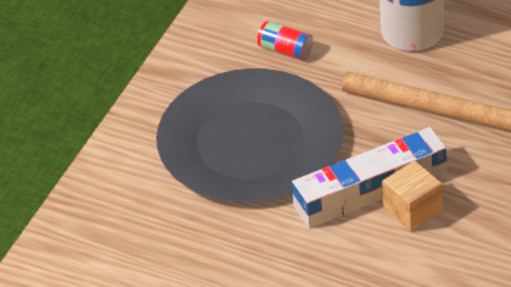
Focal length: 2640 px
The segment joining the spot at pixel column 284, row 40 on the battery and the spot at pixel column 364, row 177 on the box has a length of 0.3 meters.
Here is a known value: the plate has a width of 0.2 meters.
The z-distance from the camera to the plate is 2.9 meters.
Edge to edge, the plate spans 0.2 meters.
